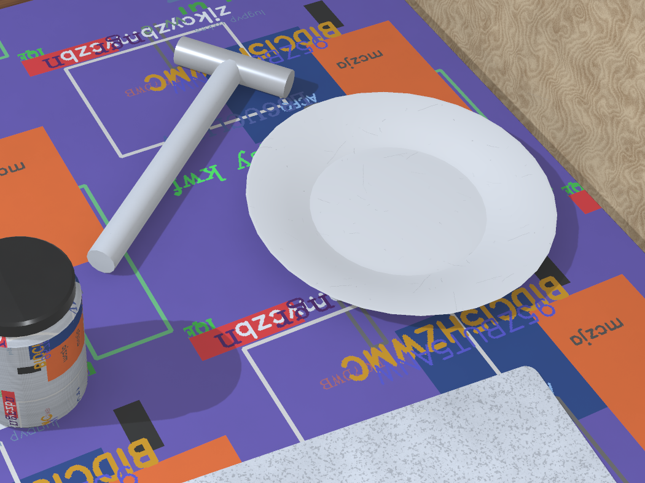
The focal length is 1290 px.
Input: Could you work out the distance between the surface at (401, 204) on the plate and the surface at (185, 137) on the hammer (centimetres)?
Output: Just about 19.3 centimetres.
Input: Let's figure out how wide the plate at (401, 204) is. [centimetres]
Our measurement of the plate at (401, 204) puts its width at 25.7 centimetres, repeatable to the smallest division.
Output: 25.7 centimetres, going by the figure you gave.
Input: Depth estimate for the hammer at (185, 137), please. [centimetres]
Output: That's 110.3 centimetres.
